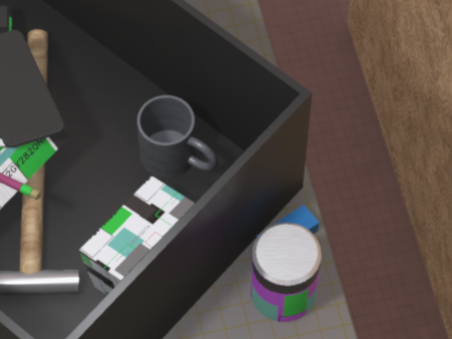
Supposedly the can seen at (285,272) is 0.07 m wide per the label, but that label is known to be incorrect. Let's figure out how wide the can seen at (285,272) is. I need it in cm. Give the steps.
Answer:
Depth ≈ 180.4 cm
Opposite edges: (252, 270), (318, 273)
Apparent size = √((318 − 252)² + (273 − 270)²) = 66 px
Focal length ≈ 1690 px
Actual size = depth × apparent size ÷ focal length = 180.4 × 66 ÷ 1690 = 7.0 cm
